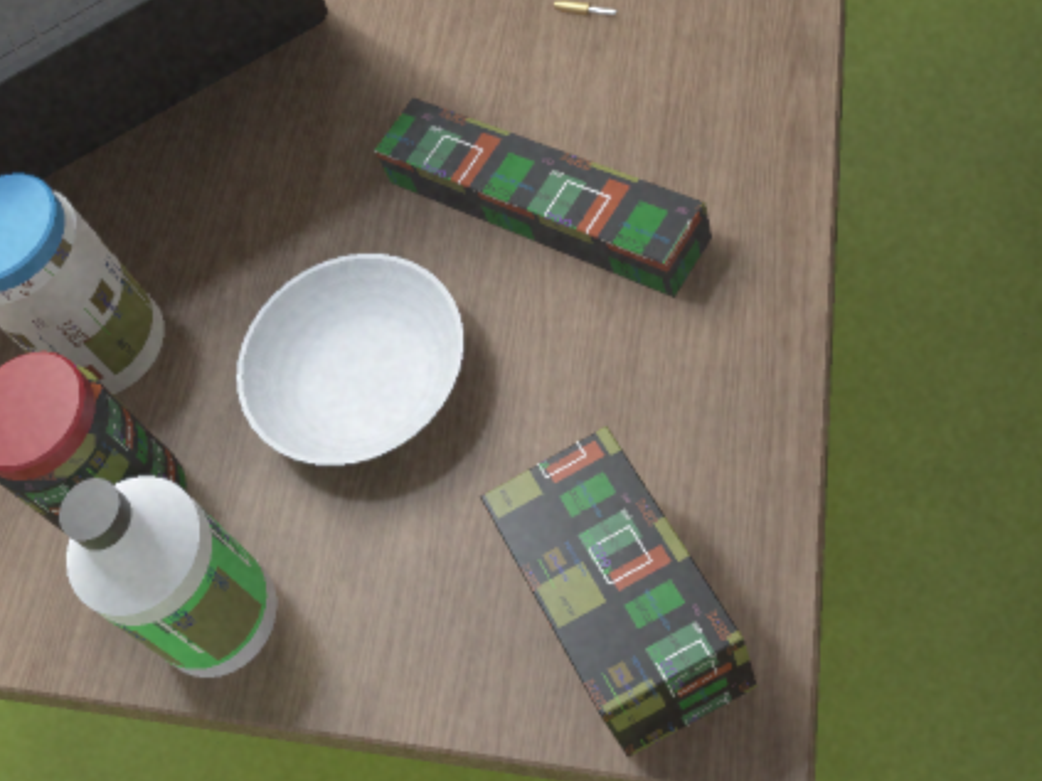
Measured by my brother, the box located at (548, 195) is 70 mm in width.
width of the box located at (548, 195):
70 mm.
